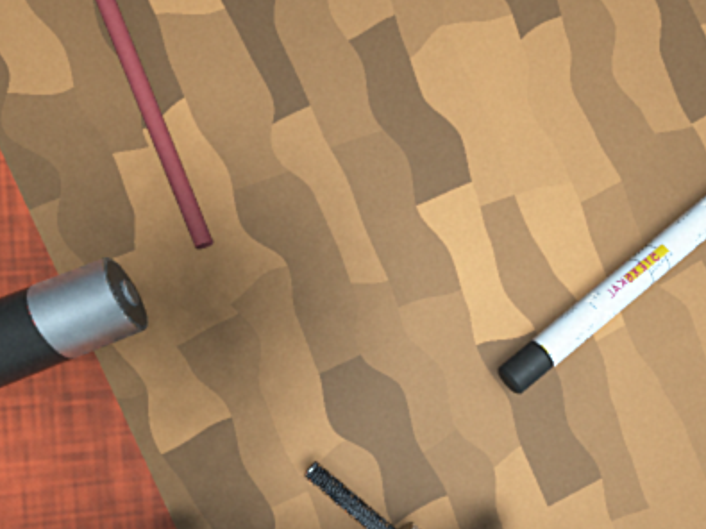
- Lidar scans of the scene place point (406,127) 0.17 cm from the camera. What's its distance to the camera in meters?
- I think there's been a mix-up: it looks like 0.168 metres, not 0.17 cm.
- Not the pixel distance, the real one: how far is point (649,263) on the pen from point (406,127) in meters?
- 0.086 metres
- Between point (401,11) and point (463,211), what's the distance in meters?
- 0.065 metres
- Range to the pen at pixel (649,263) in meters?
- 0.152 metres
